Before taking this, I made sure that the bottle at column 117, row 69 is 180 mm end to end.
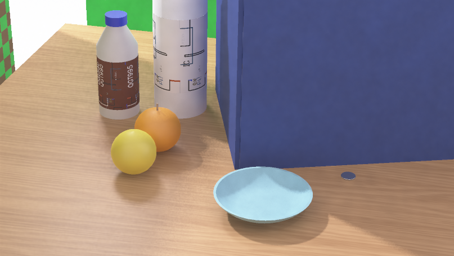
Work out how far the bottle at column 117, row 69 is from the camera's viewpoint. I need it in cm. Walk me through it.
Real size = 18.0 cm (from the question)
Edges: (115, 10), (119, 119)
Apparent size = sqrt((119 - 115)**2 + (119 - 10)**2) = 109 px
Focal length ~ 880 px
Depth = focal length * real size / apparent size = 880 * 18.0 / 109 = 145.3 cm
